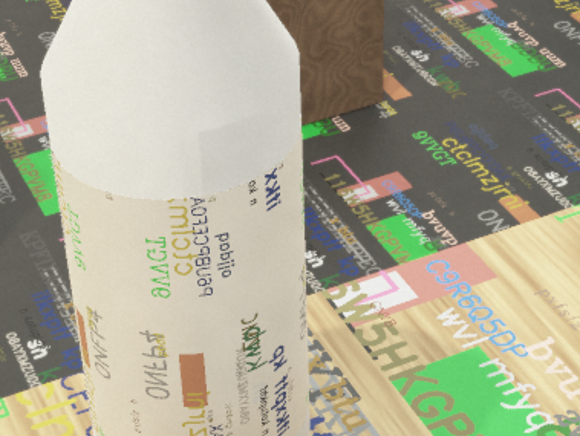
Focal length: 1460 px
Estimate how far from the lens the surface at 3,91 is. 1826 mm.
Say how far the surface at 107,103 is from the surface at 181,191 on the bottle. 29 mm.
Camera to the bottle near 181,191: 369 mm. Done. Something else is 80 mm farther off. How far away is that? 449 mm.
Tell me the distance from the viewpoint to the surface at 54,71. 373 mm.
